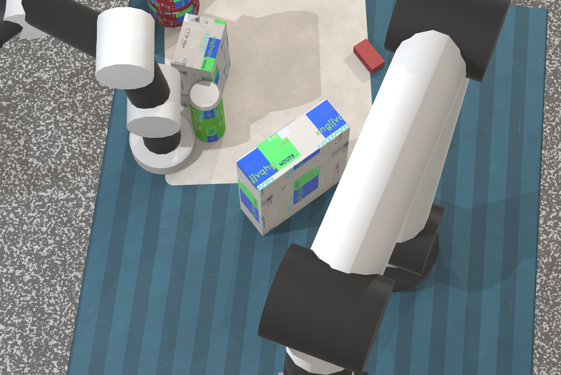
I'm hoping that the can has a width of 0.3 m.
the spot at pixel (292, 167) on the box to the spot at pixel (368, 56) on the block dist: 0.35 m
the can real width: 0.05 m
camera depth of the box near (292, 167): 1.98 m
